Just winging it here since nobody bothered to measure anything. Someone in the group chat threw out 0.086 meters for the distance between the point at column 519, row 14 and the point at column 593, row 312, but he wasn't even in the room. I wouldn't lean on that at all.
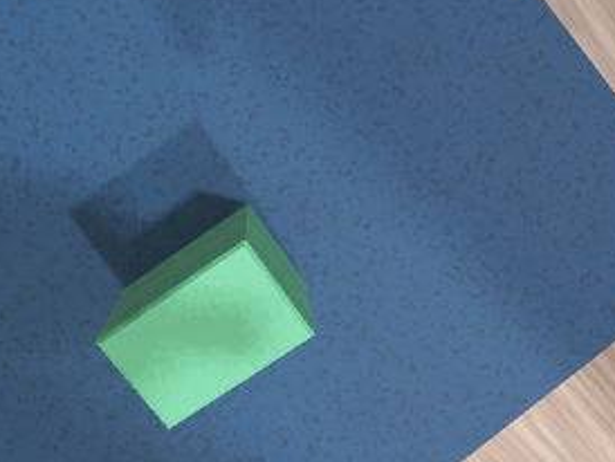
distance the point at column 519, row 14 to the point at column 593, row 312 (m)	0.089
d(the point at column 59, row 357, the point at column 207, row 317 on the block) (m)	0.069
